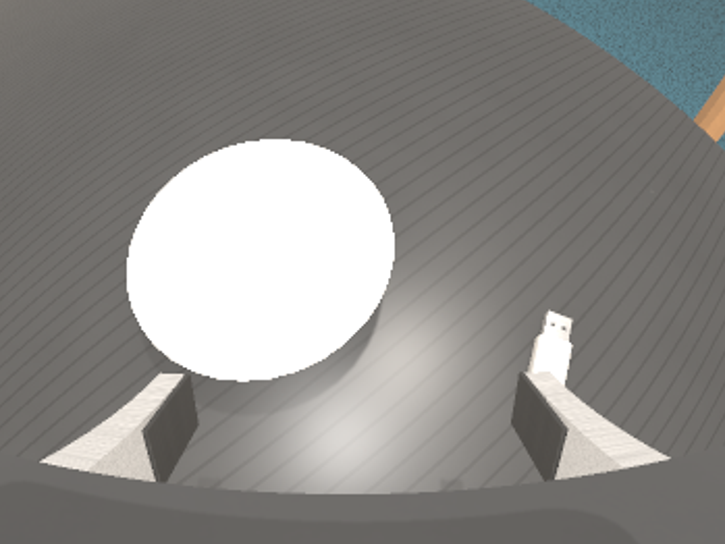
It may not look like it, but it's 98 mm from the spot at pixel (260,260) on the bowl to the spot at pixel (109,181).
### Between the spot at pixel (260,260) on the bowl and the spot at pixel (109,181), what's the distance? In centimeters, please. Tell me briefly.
That's given as 9.8 centimetres.

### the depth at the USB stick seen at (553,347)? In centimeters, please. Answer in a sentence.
The camera is 14.4 centimetres from the USB stick seen at (553,347).

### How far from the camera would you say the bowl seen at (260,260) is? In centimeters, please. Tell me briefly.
It's 16.4 centimetres away.

